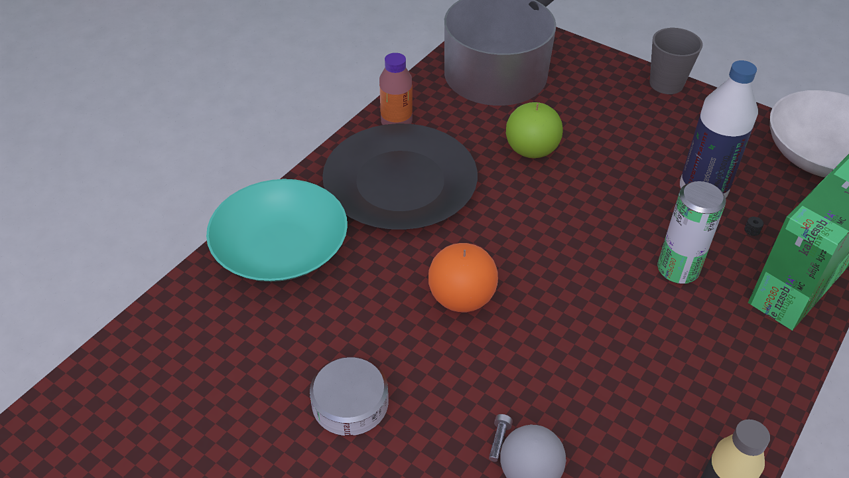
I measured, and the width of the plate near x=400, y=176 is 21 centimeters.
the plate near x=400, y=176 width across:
21 centimeters
